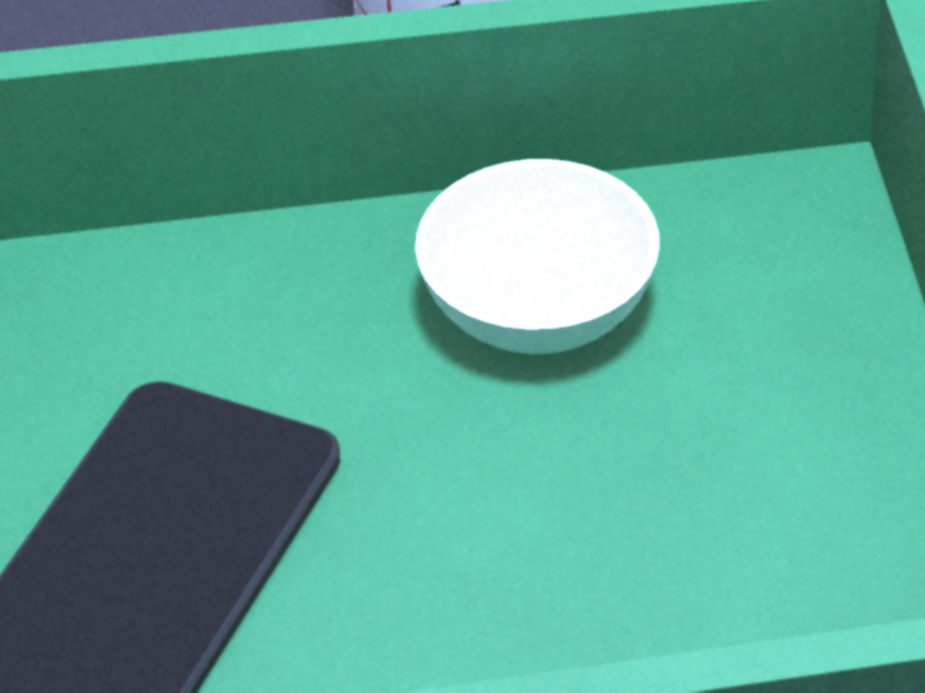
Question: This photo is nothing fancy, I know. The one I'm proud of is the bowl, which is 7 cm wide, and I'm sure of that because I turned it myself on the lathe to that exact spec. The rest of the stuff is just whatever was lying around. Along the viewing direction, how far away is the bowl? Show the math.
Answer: Actual size = 7.0 cm (from the question)
Opposite edges: (417, 256), (655, 256)
Size in pixels = 655 - 417 = 238 px
Focal length ≈ 3160 px
Distance = focal length · actual size / size in pixels = 3160 · 7.0 / 238 = 92.9 cm
